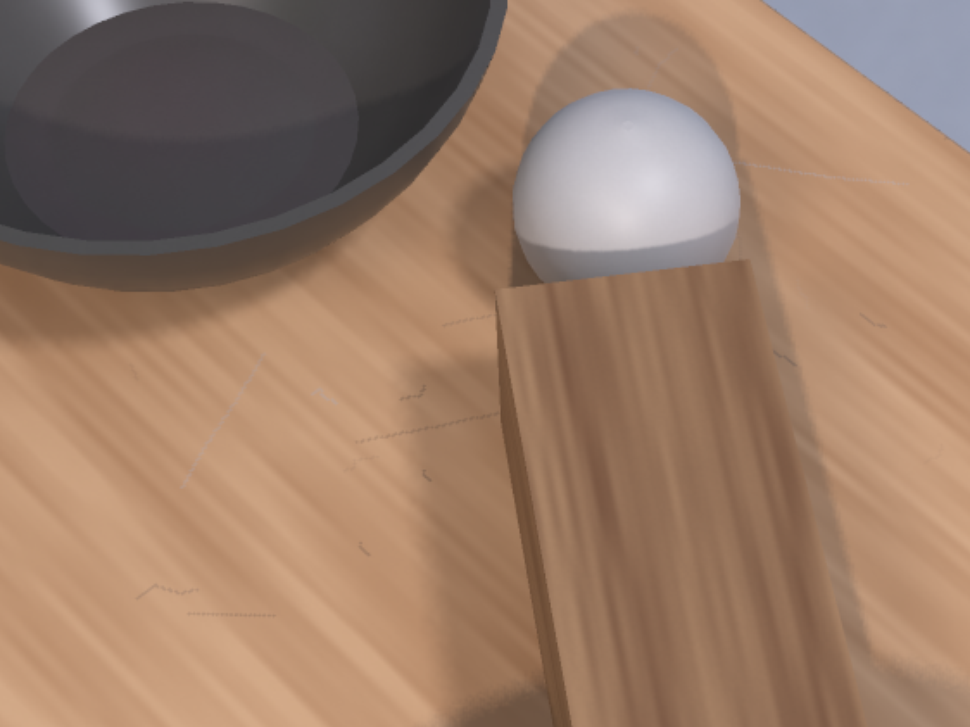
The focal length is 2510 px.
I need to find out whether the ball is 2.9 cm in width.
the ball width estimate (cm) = 3.8
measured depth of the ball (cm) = 41.9
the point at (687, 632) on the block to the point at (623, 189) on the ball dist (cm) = 8.7
